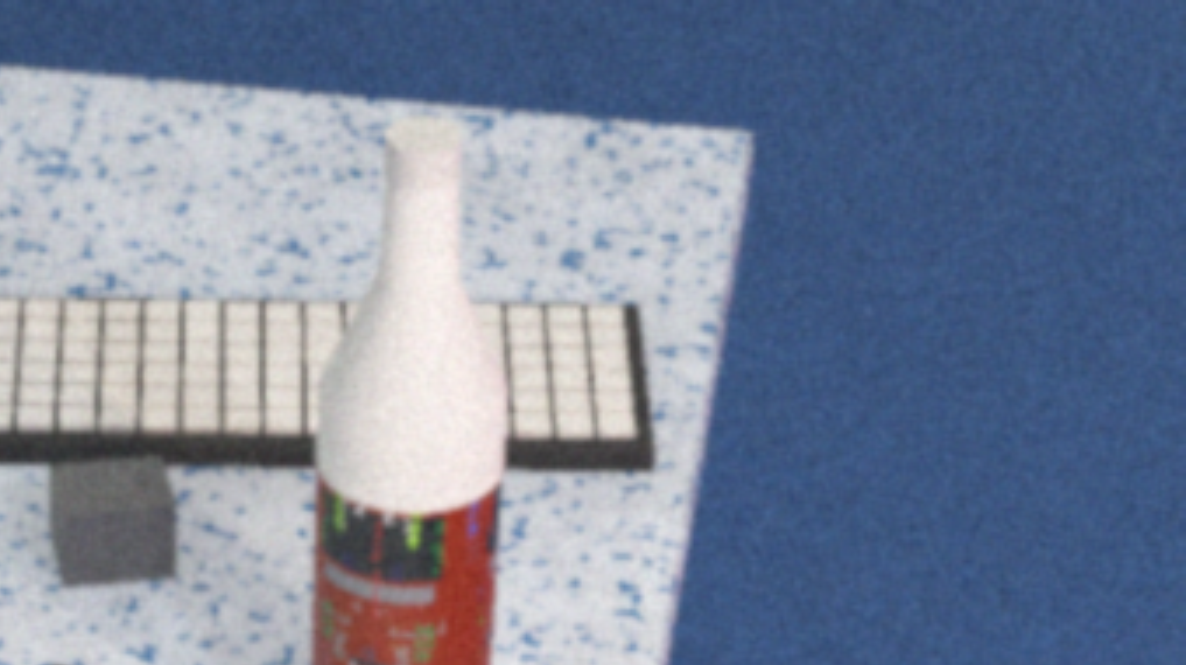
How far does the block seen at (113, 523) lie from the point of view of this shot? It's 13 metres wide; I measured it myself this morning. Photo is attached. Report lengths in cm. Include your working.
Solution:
13 metres can't be right, so I'll go by the picture.
Real span ≈ 5.6 cm
Opposite edges: (49, 527), (175, 517)
Span in pixels = √((175 − 49)² + (527 − 517)²) = 126 px
Focal length ≈ 5360 px
Depth = focal length × real span / span in pixels = 5360 × 5.6 / 126 = 238.2 cm
